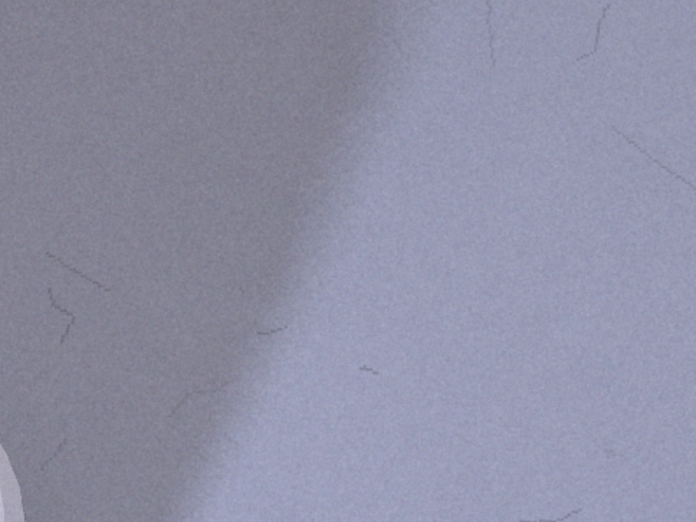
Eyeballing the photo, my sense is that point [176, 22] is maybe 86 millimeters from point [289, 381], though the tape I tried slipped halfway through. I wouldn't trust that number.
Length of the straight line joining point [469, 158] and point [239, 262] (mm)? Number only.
59
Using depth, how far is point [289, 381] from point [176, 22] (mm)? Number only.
104
